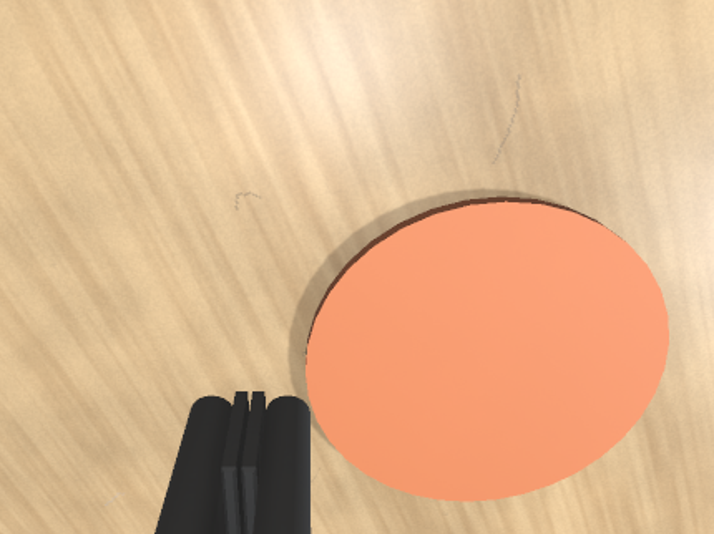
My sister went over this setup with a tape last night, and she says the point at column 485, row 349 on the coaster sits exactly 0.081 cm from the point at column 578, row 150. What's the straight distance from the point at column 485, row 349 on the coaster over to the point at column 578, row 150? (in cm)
0.081 cm can't be right. It looks like about 5.8 cm.
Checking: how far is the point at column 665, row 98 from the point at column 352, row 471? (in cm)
Just about 13.6 cm.
